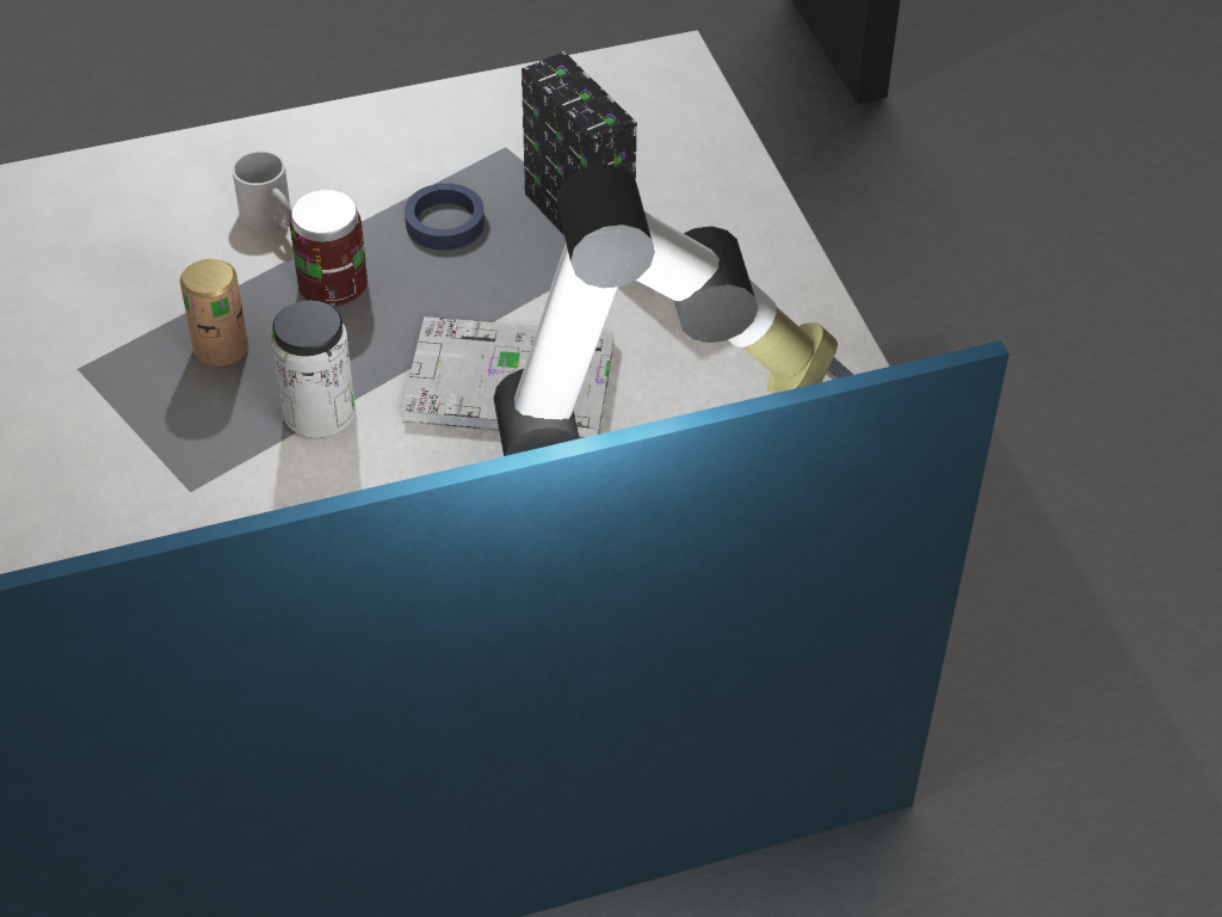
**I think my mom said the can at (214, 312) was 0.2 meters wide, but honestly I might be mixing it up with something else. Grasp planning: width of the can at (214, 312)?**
0.06 meters.

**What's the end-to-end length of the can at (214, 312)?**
0.13 meters.

